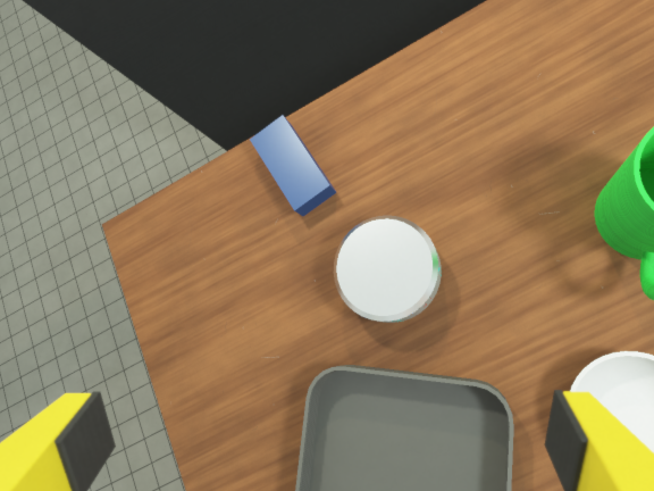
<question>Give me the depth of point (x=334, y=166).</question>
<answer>44 cm</answer>
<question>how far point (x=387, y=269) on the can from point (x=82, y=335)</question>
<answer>115.5 cm</answer>
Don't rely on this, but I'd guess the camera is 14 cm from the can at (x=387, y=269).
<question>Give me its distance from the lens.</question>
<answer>37 cm</answer>
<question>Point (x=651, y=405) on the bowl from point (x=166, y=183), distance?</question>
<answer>120.5 cm</answer>
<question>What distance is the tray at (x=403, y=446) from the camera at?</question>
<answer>37.2 cm</answer>
